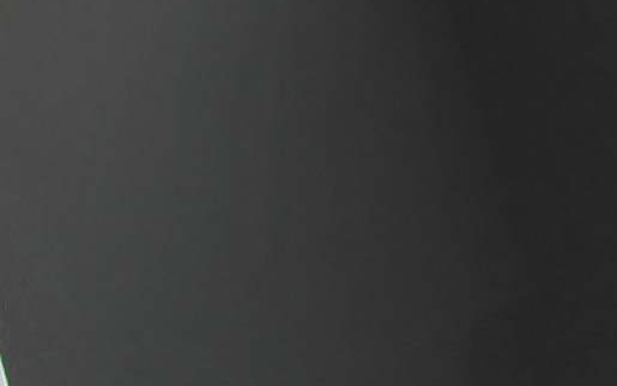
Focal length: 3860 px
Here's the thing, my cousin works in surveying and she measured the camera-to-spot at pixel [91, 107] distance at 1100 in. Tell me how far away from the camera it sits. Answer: I think there's been a mix-up: it looks like 16.1 in, not 1100 in.
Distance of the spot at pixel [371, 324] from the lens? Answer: 16.3 in
